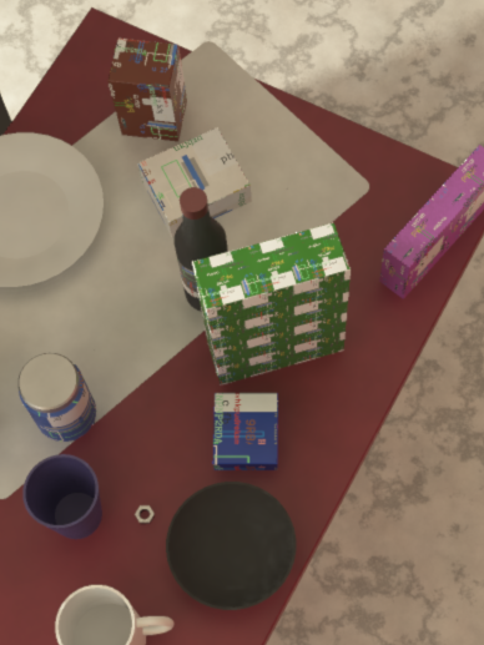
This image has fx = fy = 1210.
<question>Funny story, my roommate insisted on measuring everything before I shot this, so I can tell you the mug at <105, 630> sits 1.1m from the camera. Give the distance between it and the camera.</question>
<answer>1.1m</answer>
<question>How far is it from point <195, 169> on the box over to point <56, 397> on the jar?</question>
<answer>0.3m</answer>
